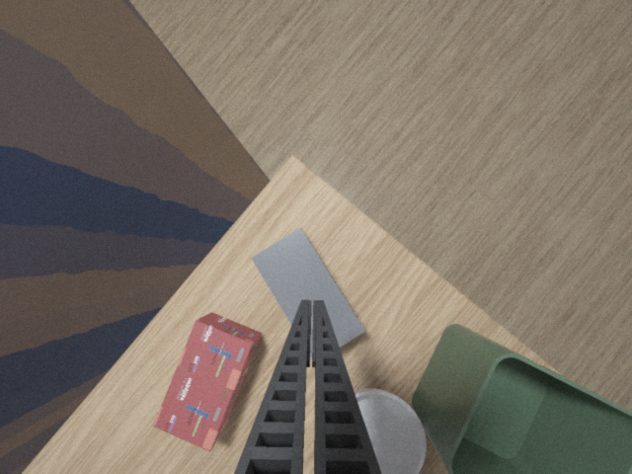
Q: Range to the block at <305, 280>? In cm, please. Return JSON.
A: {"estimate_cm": 24.9}
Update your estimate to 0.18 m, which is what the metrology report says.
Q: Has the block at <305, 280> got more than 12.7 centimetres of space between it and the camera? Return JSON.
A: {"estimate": true}
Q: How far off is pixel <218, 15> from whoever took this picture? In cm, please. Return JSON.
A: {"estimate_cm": 86.9}
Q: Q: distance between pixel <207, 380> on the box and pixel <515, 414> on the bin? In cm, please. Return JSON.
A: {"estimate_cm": 20.4}
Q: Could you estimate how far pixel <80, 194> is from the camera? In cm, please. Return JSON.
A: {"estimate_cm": 27.9}
